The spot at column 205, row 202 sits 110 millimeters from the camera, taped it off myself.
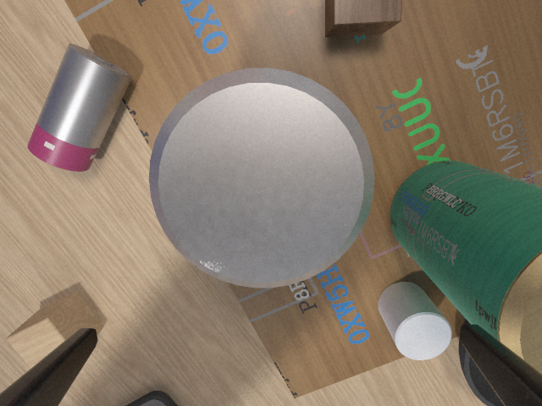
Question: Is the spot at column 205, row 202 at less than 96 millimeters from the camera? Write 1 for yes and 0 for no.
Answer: 0

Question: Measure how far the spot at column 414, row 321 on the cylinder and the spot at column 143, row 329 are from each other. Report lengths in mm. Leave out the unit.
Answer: 207

